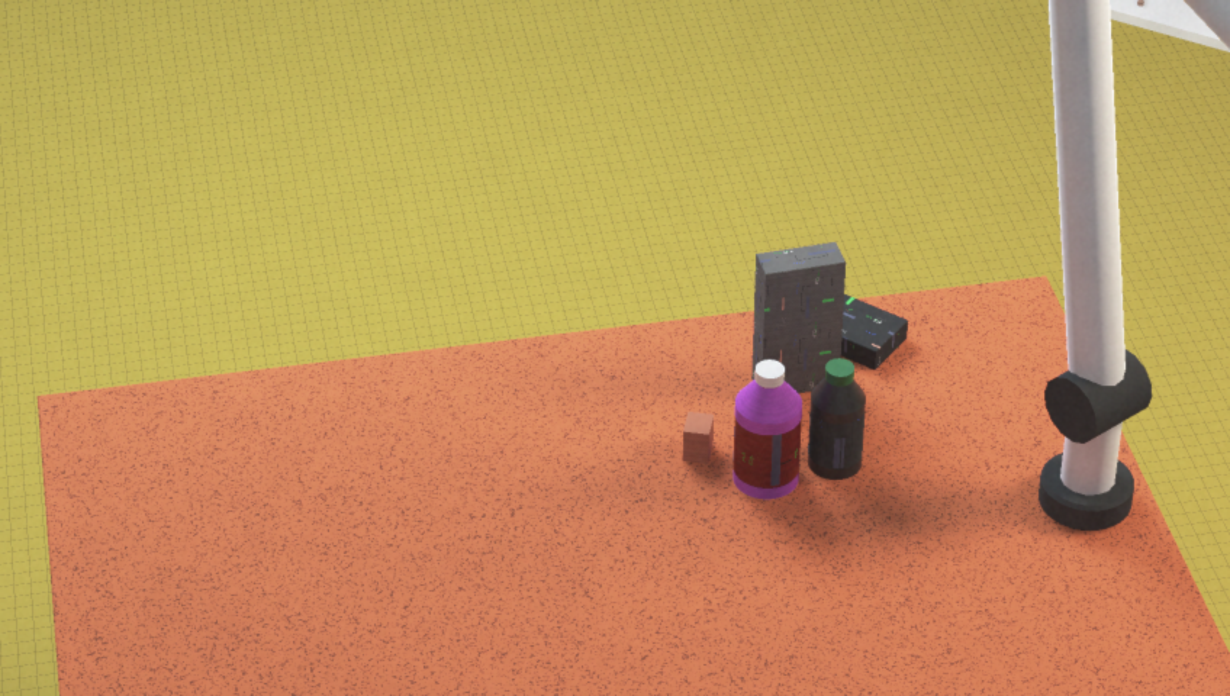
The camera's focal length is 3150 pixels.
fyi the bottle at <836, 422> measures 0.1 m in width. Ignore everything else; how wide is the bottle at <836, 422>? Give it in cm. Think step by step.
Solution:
True span ≈ 10.0 cm (your figure)
Answer: 10.0 cm
